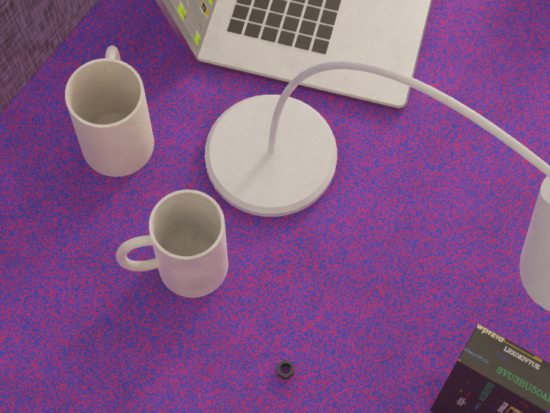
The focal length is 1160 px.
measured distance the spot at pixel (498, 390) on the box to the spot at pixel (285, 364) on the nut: 9.5 inches
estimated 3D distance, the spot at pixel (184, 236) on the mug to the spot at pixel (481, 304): 12.1 inches
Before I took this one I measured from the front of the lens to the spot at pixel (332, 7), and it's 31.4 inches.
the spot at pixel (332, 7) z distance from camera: 31.4 inches
